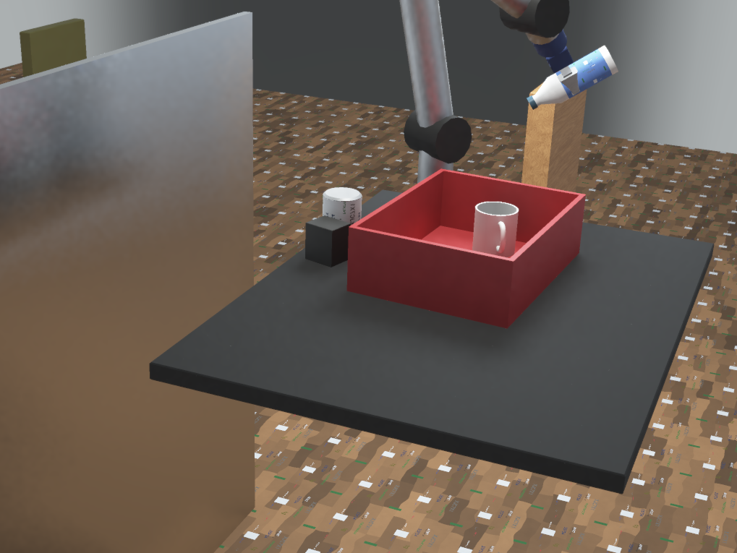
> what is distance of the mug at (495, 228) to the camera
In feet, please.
About 7 ft.
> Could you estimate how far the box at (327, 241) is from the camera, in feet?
It's roughly 6.8 ft from the lens.
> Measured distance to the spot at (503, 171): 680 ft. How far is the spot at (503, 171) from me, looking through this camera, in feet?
That 680 ft doesn't fit this picture. I'd estimate 19.3 ft.
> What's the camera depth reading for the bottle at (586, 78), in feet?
8.2 ft or so.
